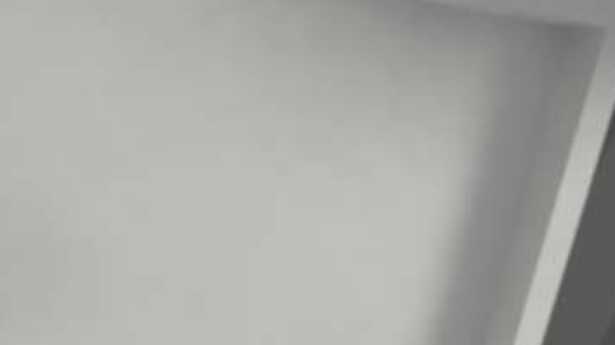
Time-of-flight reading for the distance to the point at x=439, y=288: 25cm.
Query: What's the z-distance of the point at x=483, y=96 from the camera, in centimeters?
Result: 24cm from the camera.
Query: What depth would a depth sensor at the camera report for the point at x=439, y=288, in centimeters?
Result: 25cm, going by the figure you gave.
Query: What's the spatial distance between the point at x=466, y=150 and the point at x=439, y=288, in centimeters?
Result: It comes to 5cm.
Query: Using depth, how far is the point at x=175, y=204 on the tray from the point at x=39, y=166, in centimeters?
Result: Straight line: 5cm.
